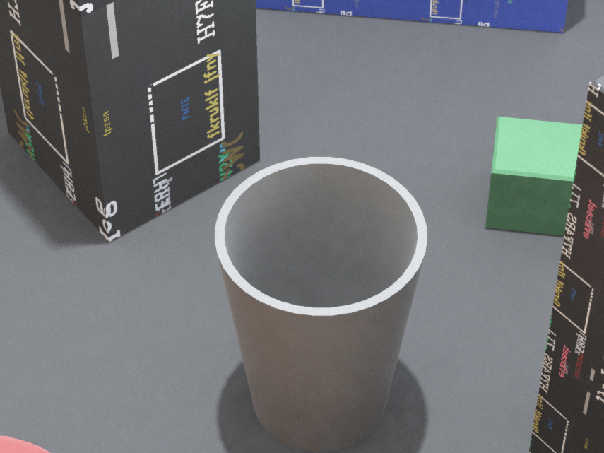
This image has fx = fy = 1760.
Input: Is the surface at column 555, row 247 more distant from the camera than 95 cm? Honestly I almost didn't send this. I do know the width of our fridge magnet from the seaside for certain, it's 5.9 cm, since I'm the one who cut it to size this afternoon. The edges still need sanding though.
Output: No
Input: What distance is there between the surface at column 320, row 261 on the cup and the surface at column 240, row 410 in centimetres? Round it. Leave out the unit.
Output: 6
